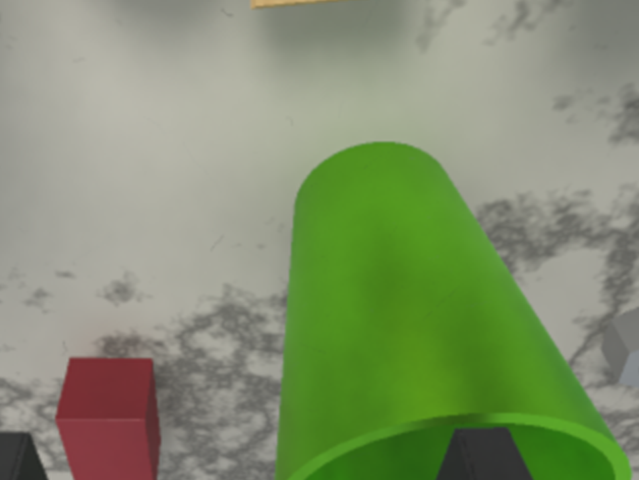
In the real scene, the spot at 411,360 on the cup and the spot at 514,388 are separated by 2 cm, point to point.
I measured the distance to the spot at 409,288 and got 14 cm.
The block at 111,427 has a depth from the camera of 23 cm.
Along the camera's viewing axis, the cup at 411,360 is 12 cm out.
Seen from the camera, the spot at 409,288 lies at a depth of 14 cm.
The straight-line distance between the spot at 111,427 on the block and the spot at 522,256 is 17 cm.
